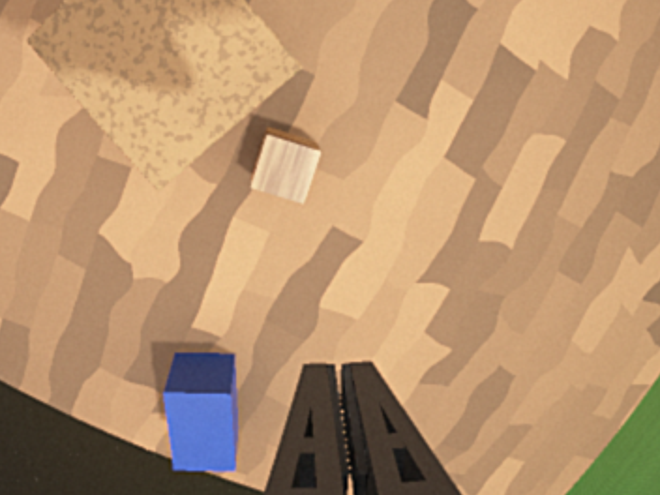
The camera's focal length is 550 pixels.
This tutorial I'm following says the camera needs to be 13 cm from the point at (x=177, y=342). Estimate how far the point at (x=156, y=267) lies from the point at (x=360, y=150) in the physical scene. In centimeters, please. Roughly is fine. 14
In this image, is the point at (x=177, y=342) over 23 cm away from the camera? yes
